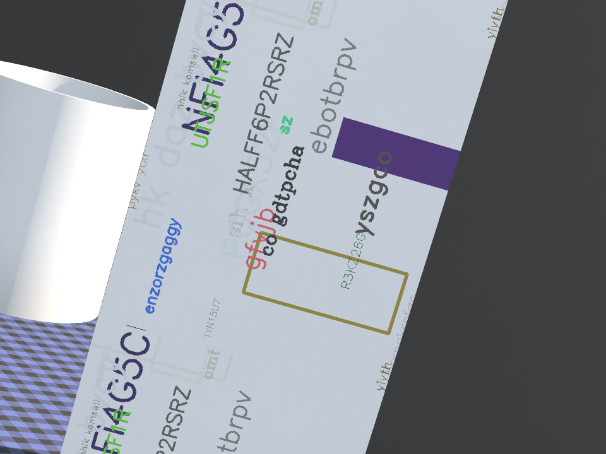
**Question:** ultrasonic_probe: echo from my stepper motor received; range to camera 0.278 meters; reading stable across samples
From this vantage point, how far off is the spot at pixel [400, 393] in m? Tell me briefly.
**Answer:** Estimated at 2.868 meters.

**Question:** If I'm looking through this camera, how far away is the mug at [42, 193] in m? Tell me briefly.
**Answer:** The camera is 0.6 meters from the mug at [42, 193].

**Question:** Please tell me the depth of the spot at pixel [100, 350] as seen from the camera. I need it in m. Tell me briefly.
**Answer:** Depth: 0.295 meters.

